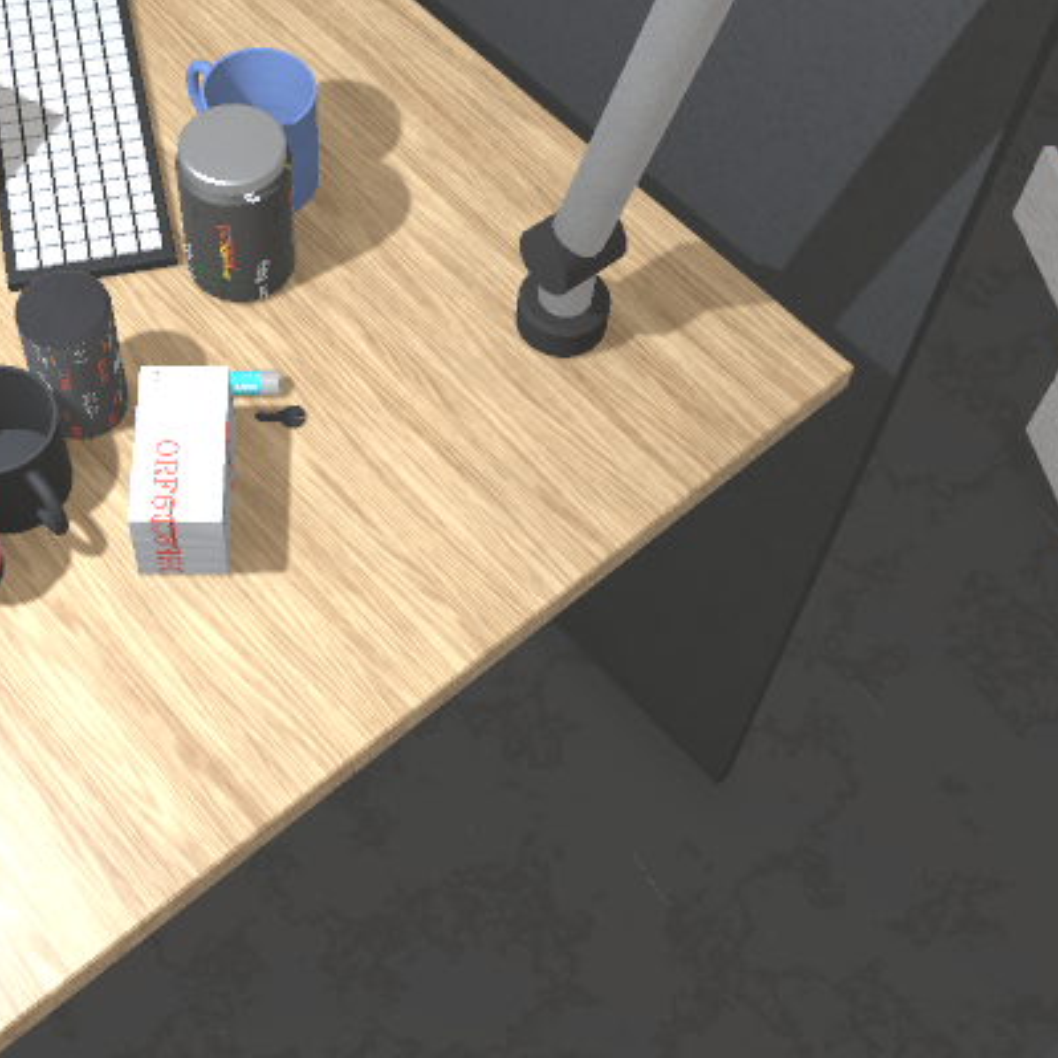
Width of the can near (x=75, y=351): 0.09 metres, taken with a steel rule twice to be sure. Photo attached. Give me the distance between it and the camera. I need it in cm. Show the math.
Real span = 9.0 cm (from the question)
Edges: (26, 366), (117, 343)
Span in pixels = sqrt((117 - 26)**2 + (366 - 343)**2) = 94 px
Focal length ~ 1820 px
Distance = focal length * real span / span in pixels = 1820 * 9.0 / 94 = 174.3 cm
